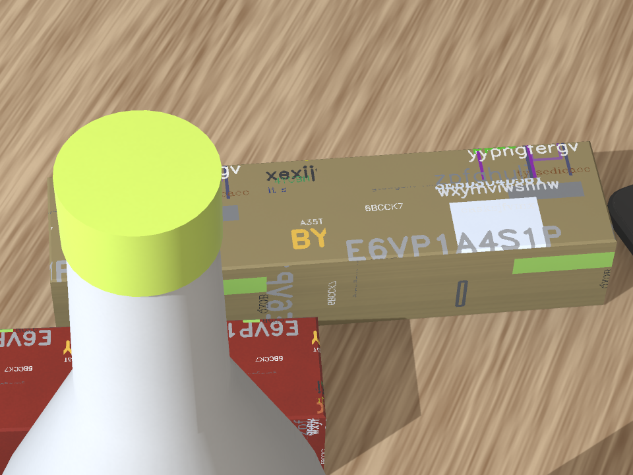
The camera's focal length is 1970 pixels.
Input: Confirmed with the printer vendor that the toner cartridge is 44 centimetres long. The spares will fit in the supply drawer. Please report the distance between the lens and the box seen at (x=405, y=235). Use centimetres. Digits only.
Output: 68.5
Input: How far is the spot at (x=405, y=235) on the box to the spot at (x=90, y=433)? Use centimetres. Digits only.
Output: 30.4
